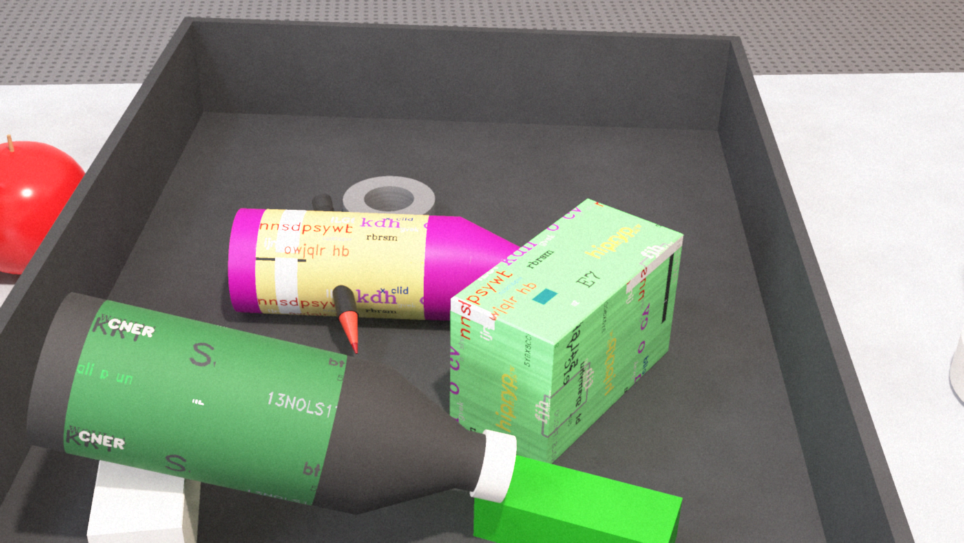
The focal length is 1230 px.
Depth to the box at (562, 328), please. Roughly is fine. Around 57 centimetres.
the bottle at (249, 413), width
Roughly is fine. Around 6 centimetres.
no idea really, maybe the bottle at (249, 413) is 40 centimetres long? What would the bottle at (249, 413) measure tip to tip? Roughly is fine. Around 20 centimetres.
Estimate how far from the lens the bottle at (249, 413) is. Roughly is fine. Around 50 centimetres.
